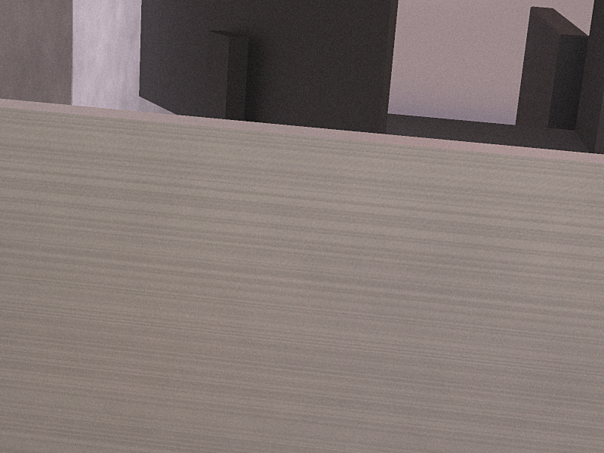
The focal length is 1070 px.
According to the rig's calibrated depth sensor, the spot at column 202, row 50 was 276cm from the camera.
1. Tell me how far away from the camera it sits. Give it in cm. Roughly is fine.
276
